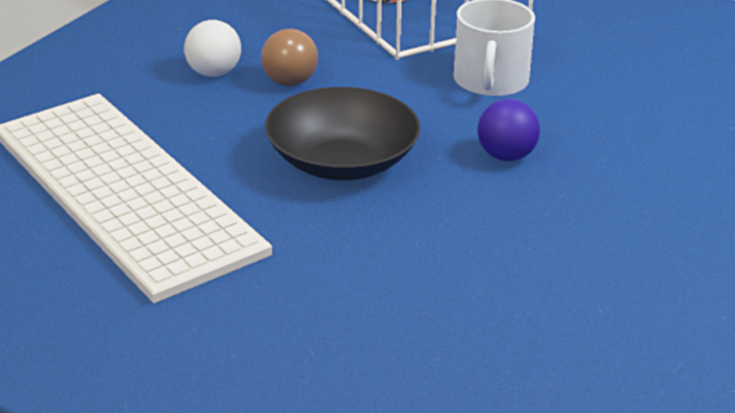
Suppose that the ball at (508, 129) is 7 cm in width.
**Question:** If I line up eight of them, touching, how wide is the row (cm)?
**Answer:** 56

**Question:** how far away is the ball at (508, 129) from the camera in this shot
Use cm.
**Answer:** 159

